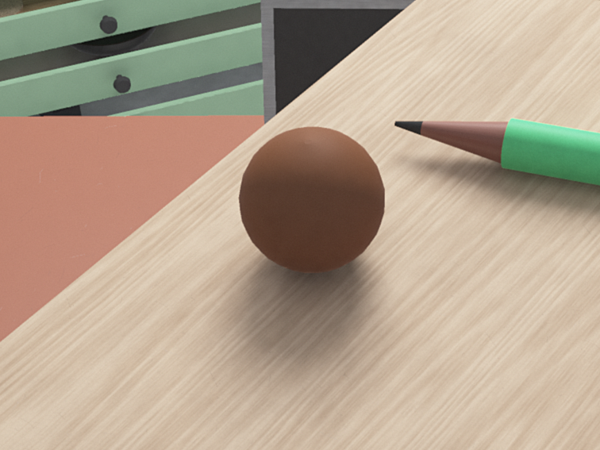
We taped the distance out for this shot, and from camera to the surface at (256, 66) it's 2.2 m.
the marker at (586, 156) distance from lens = 0.4 m
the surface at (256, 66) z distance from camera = 2.2 m
